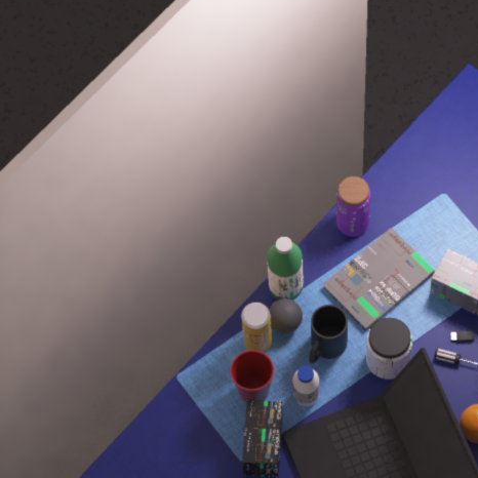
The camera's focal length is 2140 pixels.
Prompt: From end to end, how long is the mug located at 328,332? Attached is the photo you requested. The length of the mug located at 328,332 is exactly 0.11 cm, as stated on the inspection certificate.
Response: That 0.11 cm doesn't fit this picture. I'd estimate 0.11 meters.

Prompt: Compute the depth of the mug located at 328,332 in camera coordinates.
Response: Roughly 4.13 meters.

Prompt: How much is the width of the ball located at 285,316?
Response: Roughly 0.06 meters.

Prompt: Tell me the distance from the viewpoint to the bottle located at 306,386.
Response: Roughly 3.99 meters.

